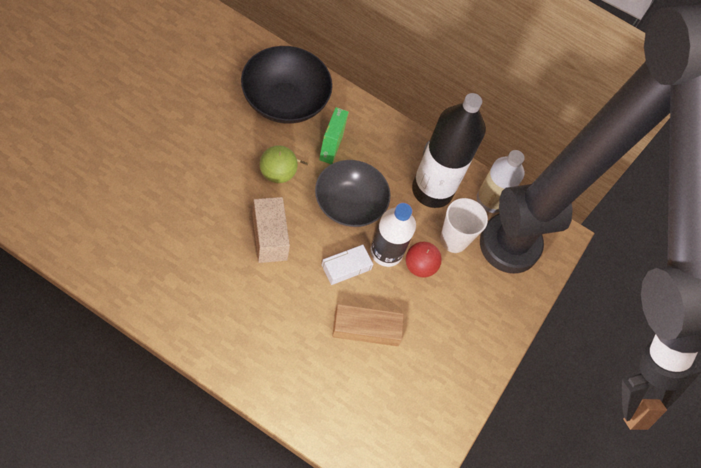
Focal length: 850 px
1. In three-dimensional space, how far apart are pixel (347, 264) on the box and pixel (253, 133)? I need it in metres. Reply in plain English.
A string stretched from pixel (347, 264) on the box to pixel (253, 133) would measure 0.35 meters.
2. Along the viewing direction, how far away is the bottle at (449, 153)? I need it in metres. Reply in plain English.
The depth of the bottle at (449, 153) is 1.53 meters.
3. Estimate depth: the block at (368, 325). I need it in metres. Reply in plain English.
The camera is separated from the block at (368, 325) by 1.54 meters.
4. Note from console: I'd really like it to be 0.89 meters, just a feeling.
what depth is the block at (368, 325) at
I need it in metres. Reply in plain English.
Along the camera's viewing axis, the block at (368, 325) is 1.54 meters out.
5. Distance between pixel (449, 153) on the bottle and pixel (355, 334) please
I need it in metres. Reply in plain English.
Between pixel (449, 153) on the bottle and pixel (355, 334), the distance is 0.37 meters.
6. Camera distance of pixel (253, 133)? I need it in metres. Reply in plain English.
Relative to the camera, pixel (253, 133) sits at a depth of 1.73 meters.
